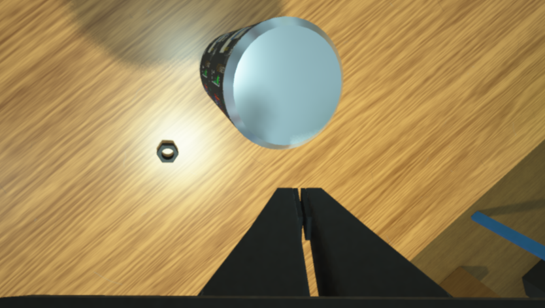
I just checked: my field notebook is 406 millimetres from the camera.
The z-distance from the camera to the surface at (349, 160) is 318 millimetres.
